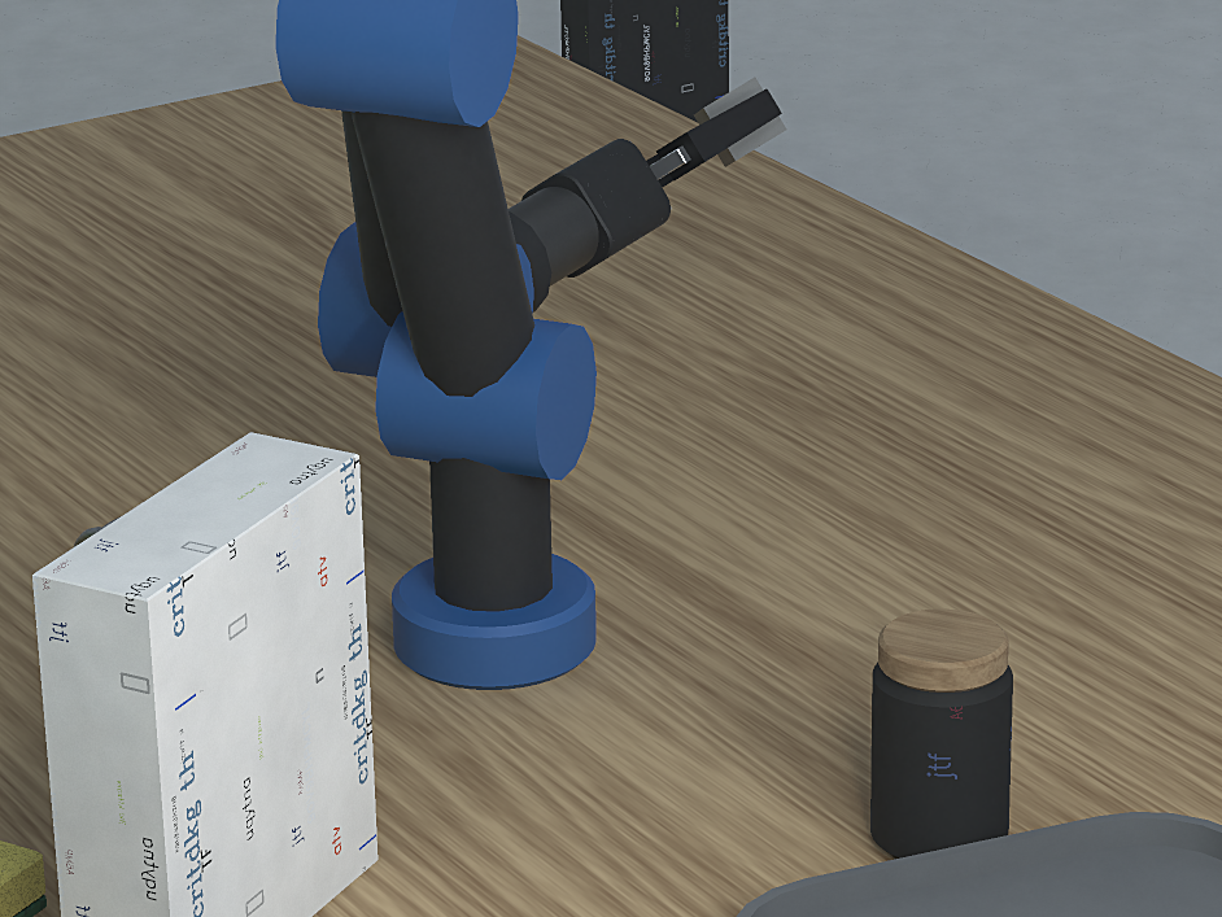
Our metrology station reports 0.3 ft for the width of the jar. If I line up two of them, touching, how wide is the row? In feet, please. That comes to 0.6 ft.
